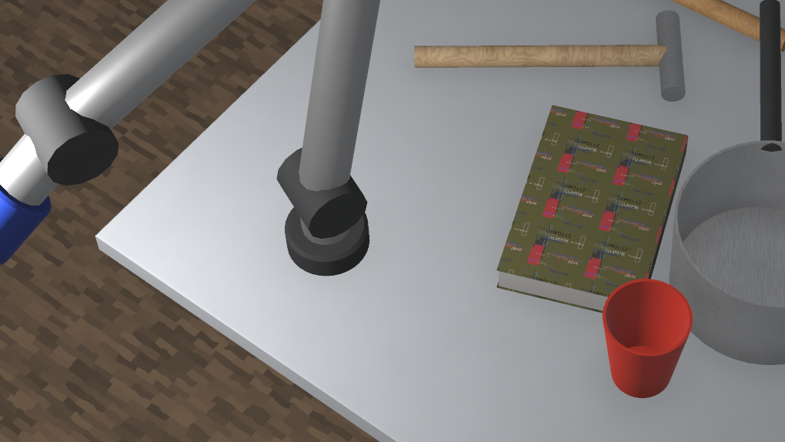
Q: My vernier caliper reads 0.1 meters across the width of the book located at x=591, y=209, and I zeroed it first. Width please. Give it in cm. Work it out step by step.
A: Physical size = 10.0 cm (given)
Answer: 10.0 cm
